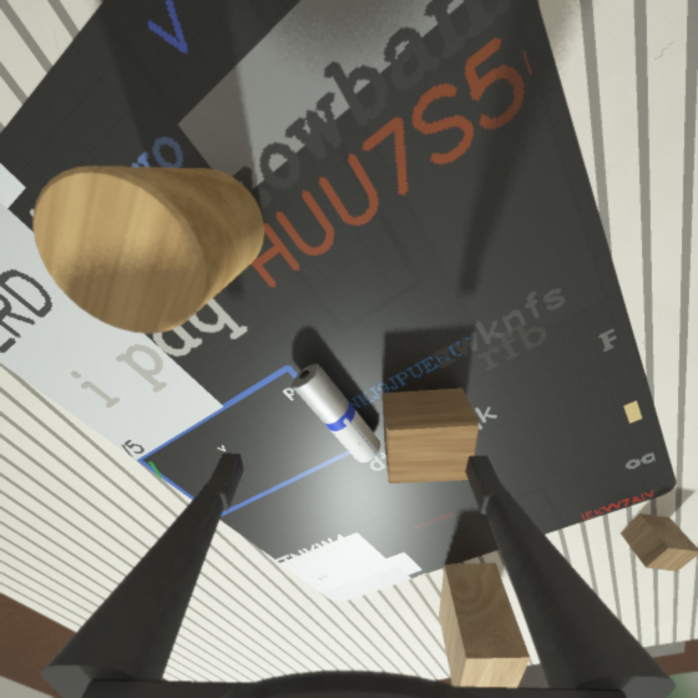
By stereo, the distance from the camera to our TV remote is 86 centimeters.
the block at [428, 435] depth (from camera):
16 centimeters
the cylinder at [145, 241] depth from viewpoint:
8 centimeters
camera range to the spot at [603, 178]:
14 centimeters
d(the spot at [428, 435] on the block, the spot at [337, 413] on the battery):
5 centimeters
